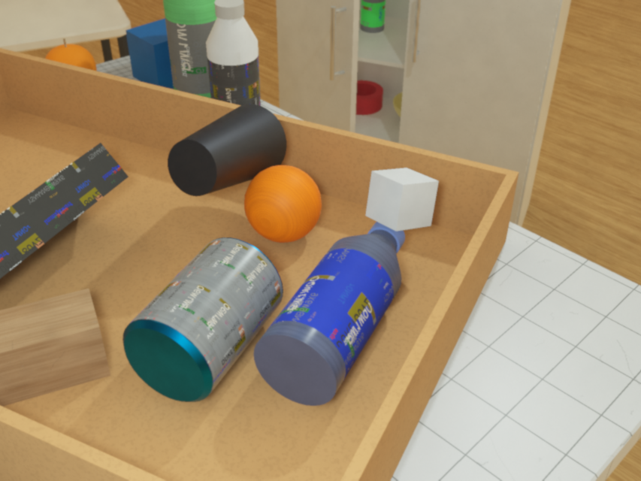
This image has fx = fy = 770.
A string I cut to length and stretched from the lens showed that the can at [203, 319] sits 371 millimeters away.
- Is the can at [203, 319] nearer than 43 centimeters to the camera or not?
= Yes
